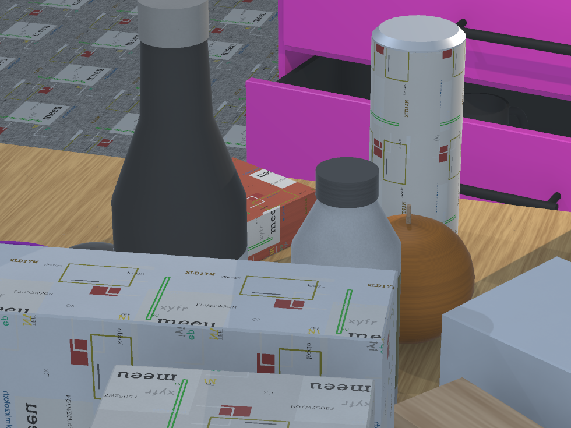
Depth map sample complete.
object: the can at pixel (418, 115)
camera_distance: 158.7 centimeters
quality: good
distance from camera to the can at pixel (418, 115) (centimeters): 158.7
